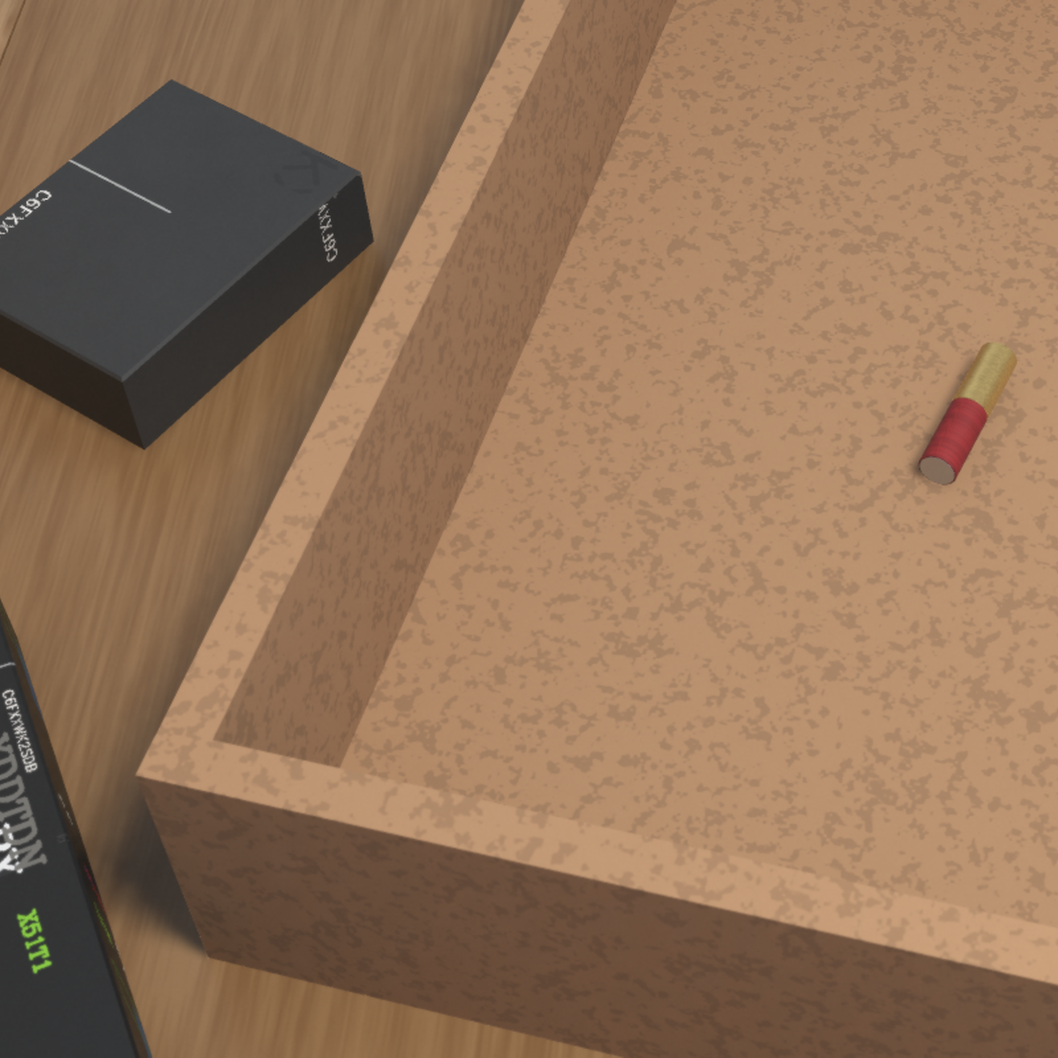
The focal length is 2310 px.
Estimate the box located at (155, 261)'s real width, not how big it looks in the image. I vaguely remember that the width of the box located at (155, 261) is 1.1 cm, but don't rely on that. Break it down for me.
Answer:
Distance: about 63.1 cm
Endpoints: (18, 377), (284, 135)
Apparent span = sqrt((284 - 18)^2 + (377 - 135)^2) = 360 px
Actual span = distance * apparent span / focal length = 63.1 * 360 / 2310 = 9.8 cm
